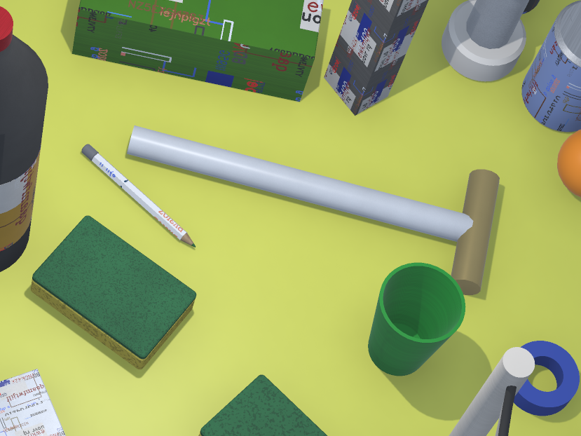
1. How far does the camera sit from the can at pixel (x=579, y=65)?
Roughly 166 centimeters.
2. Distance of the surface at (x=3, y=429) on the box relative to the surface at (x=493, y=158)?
Roughly 51 centimeters.
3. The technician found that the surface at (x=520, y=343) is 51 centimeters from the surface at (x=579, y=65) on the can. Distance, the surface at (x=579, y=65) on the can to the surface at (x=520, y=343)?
51 centimeters.
